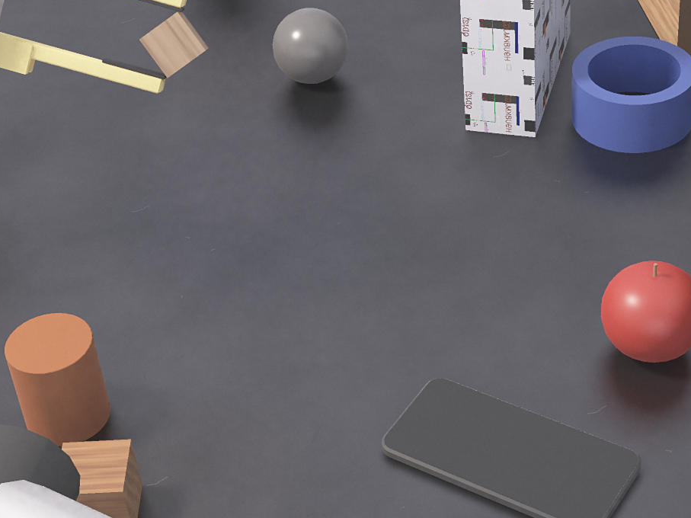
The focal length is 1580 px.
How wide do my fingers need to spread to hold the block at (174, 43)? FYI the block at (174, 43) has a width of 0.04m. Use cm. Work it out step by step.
Real size = 4.0 cm (as stated)
So the width is 4.0 cm.
